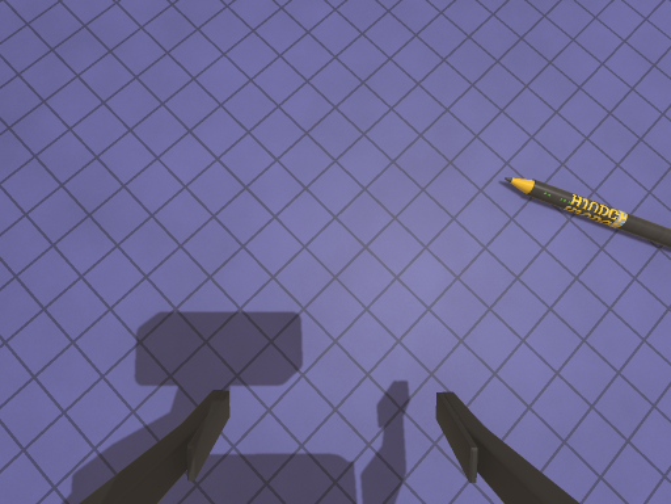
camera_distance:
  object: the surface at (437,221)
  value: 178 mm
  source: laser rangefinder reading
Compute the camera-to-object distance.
178 mm

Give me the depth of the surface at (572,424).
163 mm

